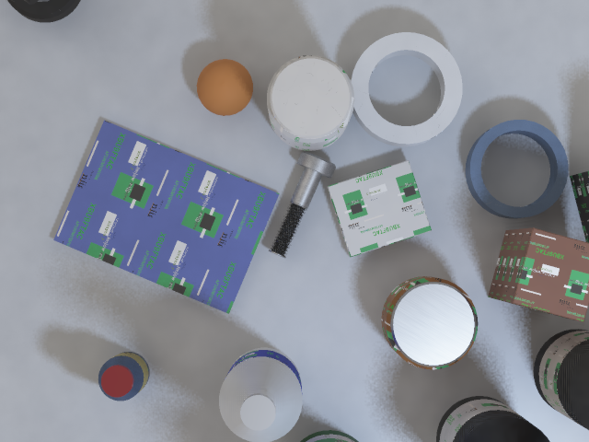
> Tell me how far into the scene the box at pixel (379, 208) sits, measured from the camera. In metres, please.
1.74
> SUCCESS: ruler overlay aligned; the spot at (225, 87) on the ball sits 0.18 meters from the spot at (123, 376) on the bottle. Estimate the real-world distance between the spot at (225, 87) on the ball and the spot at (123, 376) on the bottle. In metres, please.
0.18
